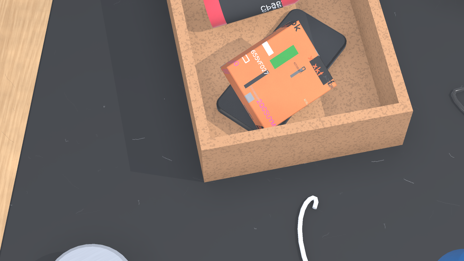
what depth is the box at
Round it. 104 centimetres
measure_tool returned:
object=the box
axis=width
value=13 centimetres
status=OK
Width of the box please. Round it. 13 centimetres
